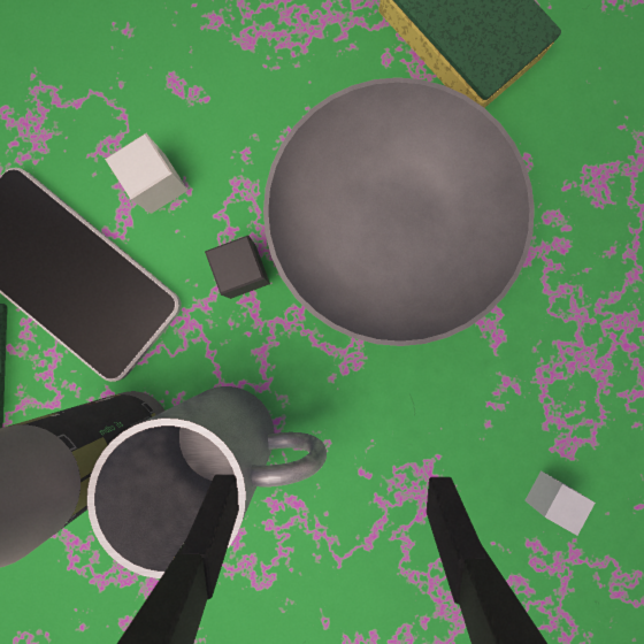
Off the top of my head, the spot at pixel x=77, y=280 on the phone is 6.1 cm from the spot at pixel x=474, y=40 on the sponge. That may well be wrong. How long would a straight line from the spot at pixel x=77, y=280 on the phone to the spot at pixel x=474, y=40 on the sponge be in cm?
Around 31.6 cm, point to point.
